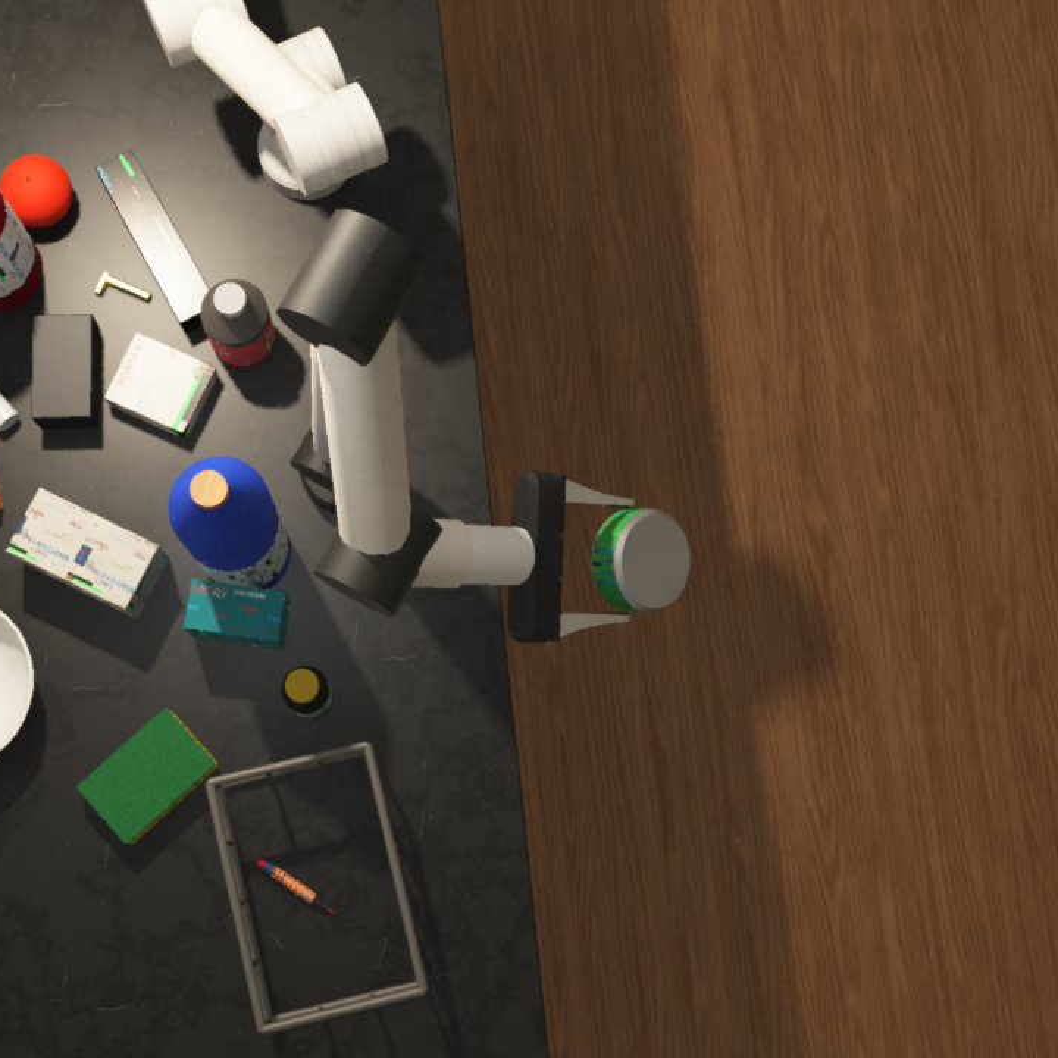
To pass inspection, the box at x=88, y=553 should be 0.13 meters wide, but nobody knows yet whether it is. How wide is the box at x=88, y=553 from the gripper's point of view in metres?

Edge to edge, the box at x=88, y=553 spans 0.07 meters.

